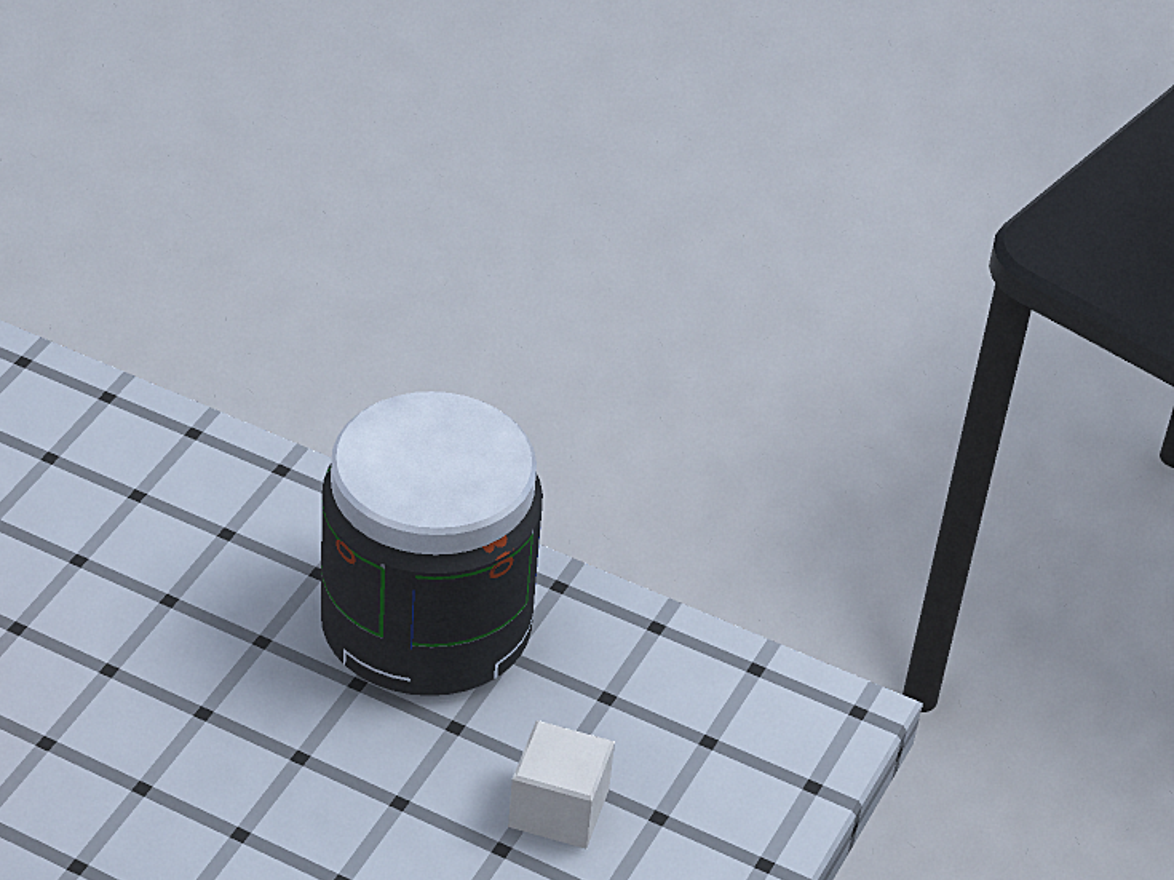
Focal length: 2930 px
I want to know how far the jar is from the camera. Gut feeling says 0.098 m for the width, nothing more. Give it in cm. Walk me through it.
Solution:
Real span ≈ 8.6 cm
Edges: (322, 535), (537, 551)
Span in the image = √((537 − 322)² + (551 − 535)²) = 216 px
Distance = focal length × real span ÷ span in the image = 2930 × 8.6 ÷ 216 = 116.7 cm
